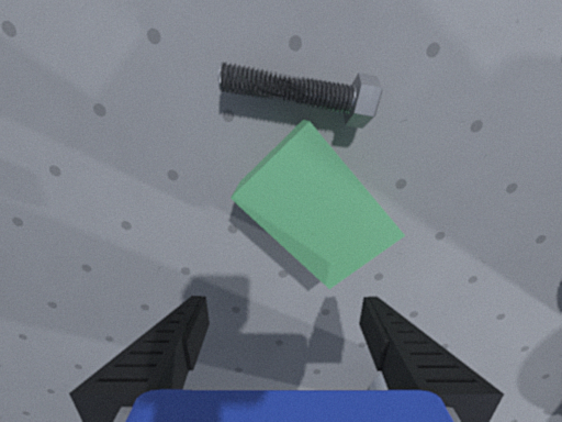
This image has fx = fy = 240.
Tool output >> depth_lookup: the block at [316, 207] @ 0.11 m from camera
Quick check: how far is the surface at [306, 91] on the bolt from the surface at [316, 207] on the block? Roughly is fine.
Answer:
0.05 m
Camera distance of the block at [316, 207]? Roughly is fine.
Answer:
0.11 m
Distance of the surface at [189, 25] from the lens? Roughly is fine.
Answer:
0.11 m
